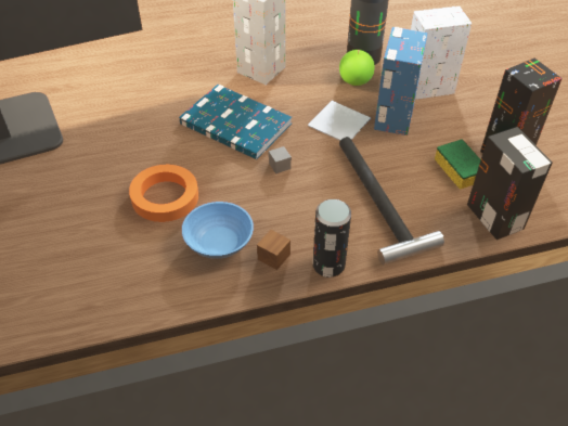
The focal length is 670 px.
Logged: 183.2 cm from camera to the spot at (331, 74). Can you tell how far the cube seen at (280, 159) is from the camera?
It's 155.4 cm away.

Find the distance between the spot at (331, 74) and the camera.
The stated value is 183.2 cm.

